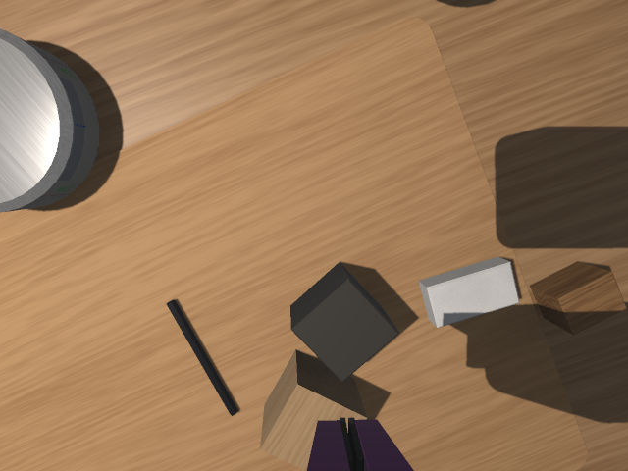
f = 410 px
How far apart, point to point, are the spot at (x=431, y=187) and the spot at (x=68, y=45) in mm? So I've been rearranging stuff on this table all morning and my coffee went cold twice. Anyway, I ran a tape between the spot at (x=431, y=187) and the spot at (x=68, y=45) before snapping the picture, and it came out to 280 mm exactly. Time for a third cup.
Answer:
280
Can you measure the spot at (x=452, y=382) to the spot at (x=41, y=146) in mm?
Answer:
343
